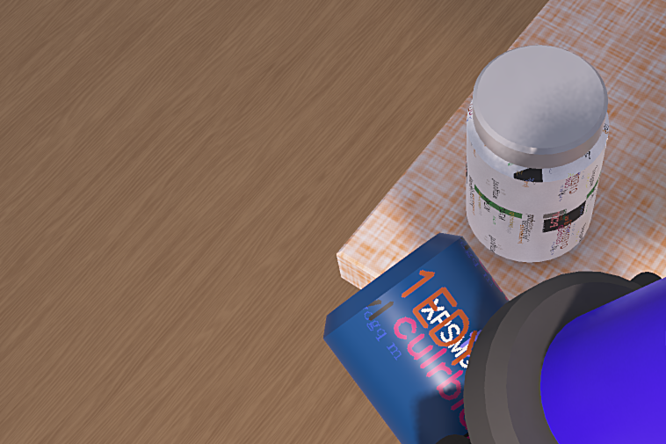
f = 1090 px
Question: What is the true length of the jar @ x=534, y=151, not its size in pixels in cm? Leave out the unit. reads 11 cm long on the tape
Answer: 11

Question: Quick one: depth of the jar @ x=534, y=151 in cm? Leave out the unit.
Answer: 47.7

